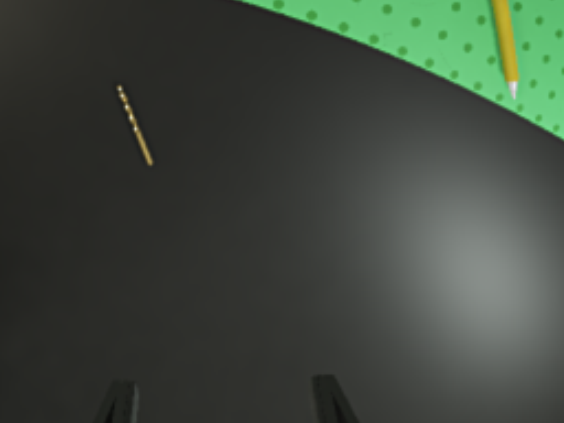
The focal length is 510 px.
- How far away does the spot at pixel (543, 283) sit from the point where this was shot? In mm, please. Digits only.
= 438
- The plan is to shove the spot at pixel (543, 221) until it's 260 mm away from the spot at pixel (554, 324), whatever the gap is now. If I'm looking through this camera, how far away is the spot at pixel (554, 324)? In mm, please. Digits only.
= 479
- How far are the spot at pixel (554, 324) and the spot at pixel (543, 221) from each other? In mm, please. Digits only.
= 154
